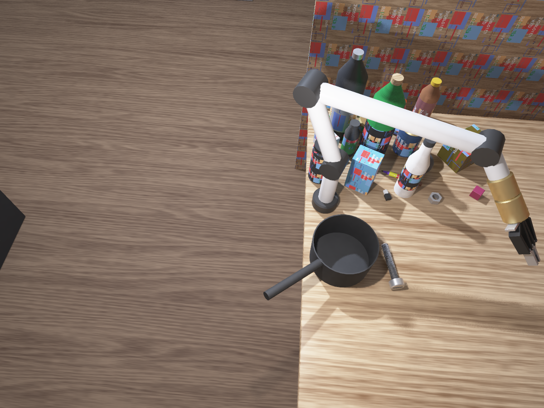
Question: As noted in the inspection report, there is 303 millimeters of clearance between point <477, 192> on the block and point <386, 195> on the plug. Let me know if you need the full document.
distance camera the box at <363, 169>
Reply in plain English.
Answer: The box at <363, 169> has a depth from the camera of 1268 millimeters.

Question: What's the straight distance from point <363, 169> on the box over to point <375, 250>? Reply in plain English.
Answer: From point <363, 169> on the box to point <375, 250> it is 267 millimeters.

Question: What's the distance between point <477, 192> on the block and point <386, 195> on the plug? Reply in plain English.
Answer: A string stretched from point <477, 192> on the block to point <386, 195> on the plug would measure 303 millimeters.

